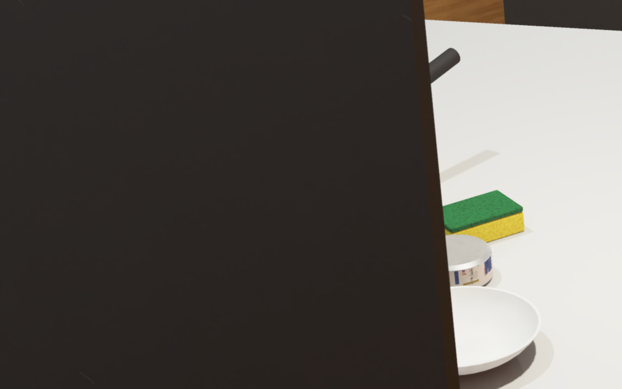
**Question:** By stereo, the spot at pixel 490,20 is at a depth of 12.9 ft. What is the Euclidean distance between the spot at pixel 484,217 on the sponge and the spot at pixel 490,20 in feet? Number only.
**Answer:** 7.9

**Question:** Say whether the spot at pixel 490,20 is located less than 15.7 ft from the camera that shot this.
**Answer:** Yes.

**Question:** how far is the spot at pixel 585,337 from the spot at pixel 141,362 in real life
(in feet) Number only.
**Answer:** 1.5

